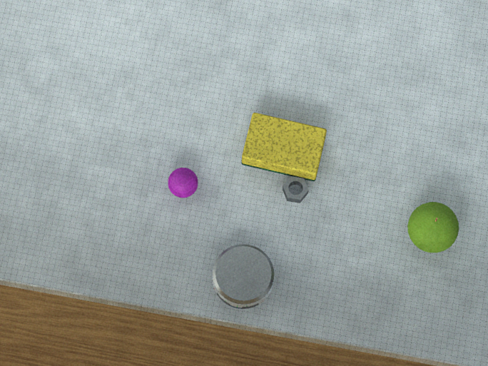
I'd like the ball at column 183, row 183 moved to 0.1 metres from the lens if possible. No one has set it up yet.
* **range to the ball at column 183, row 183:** 2.6 metres
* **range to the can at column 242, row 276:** 2.6 metres
